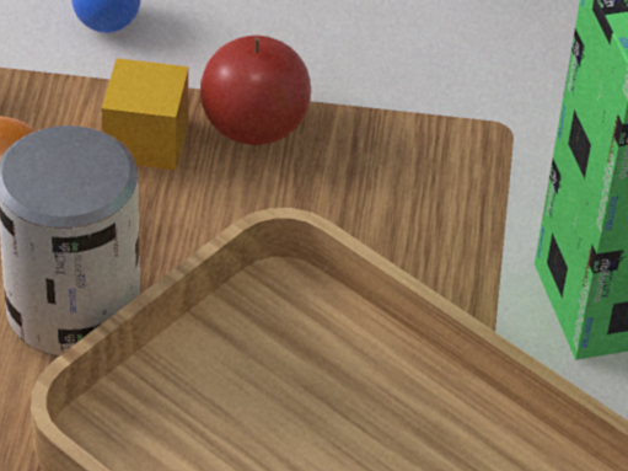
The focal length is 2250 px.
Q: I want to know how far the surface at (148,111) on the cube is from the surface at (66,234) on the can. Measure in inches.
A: 6.5
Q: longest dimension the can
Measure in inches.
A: 4.6
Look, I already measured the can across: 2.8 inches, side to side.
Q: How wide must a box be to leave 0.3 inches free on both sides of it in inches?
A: 3.4
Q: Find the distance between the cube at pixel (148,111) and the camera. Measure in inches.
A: 50
